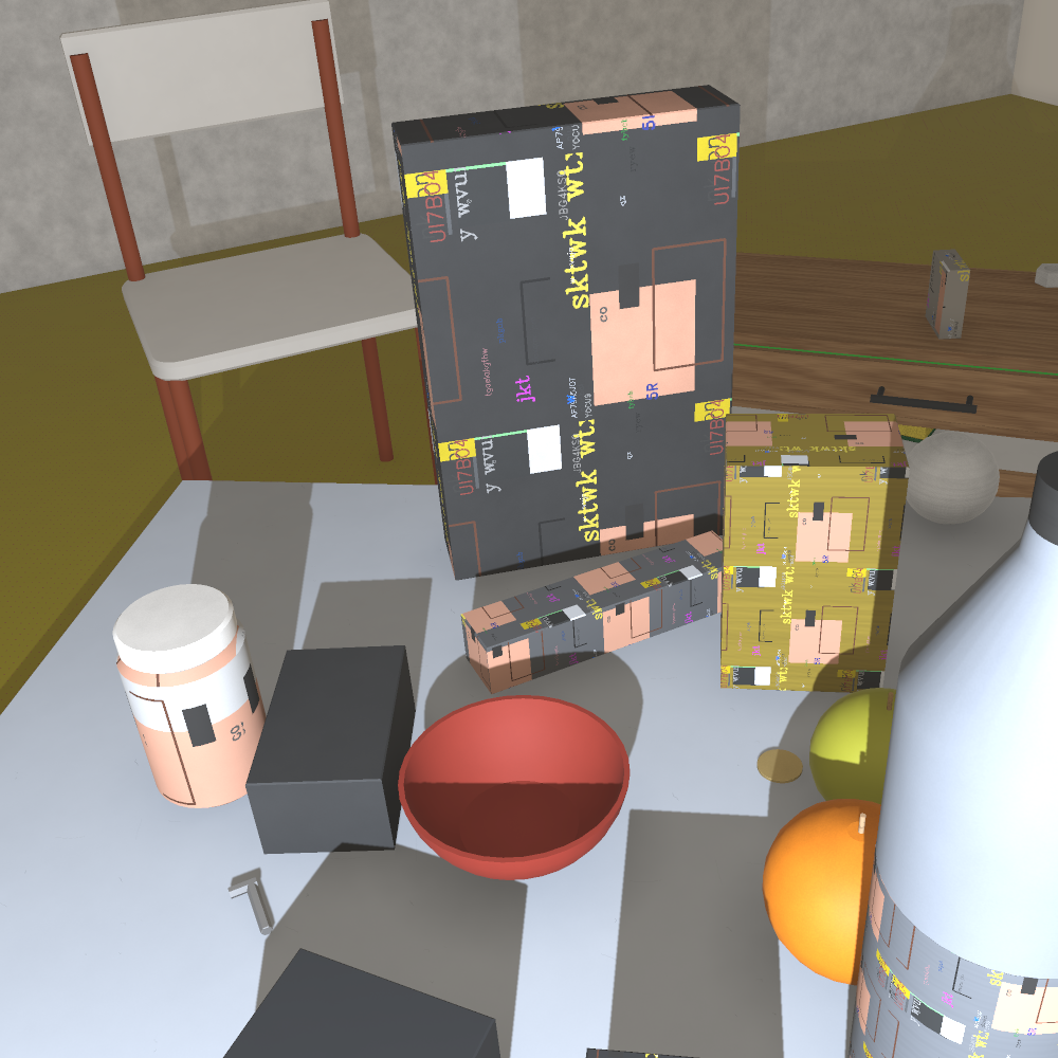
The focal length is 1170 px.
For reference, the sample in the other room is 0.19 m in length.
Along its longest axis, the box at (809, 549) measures 0.168 m.
